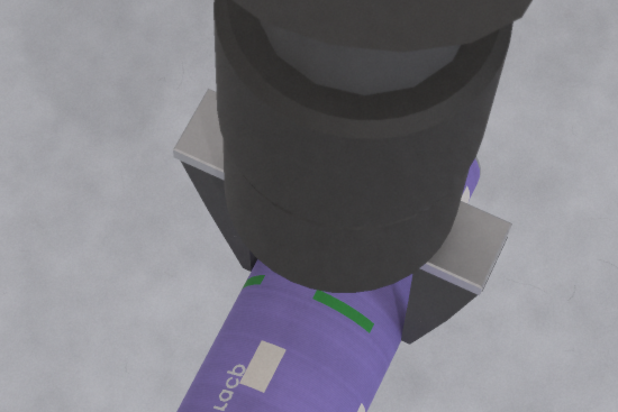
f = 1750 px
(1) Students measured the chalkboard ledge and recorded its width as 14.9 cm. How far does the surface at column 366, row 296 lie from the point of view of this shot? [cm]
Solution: Around 54 centimetres
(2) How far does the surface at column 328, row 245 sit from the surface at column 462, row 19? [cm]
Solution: Around 12.4 centimetres
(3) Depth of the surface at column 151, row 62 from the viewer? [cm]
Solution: Around 95.8 centimetres
